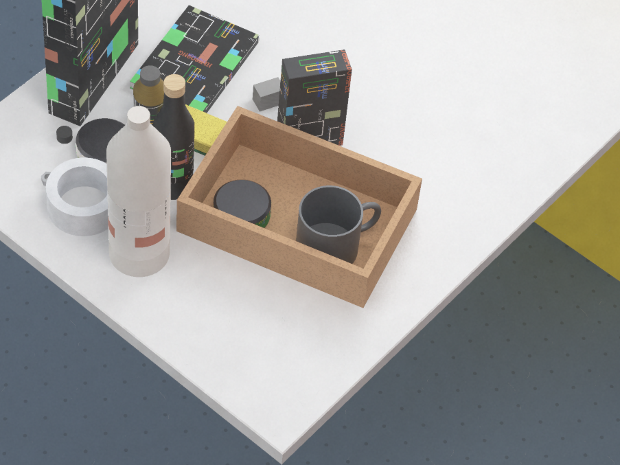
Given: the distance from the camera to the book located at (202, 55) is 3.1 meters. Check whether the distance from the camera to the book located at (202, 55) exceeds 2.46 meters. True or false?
True
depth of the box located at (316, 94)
2.92 meters
